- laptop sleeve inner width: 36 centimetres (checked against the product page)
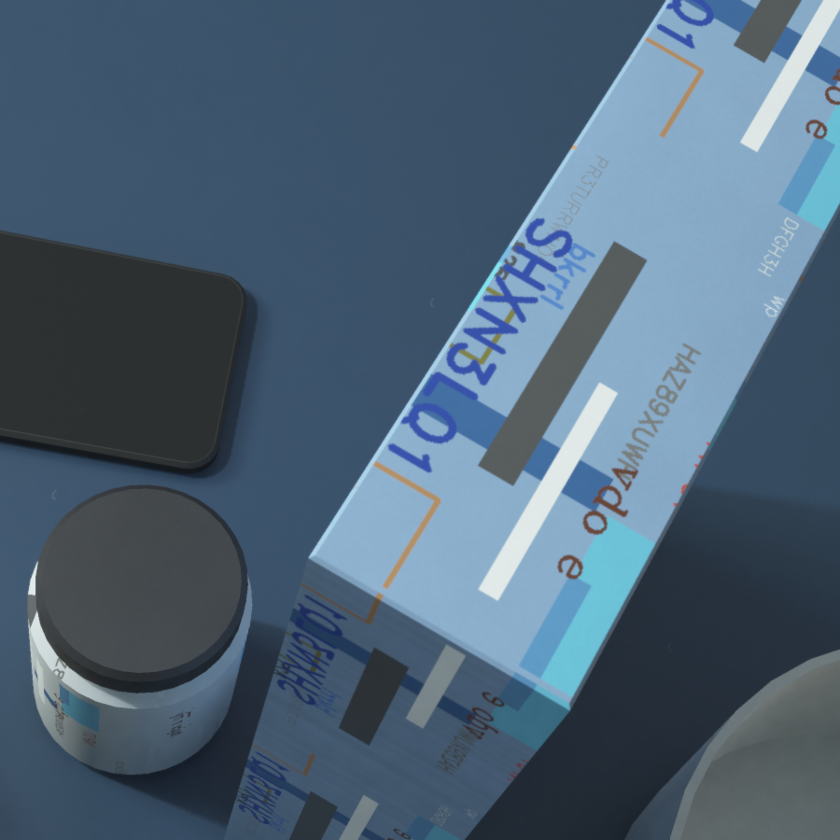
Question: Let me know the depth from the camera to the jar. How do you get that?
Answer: Actual span ≈ 6.2 cm
Opposite edges: (29, 634), (249, 625)
Apparent span = √((249 - 29)² + (634 - 625)²) = 220 px
Focal length ≈ 1940 px
Distance = focal length · actual span / apparent span = 1940 · 6.2 / 220 = 54.7 cm
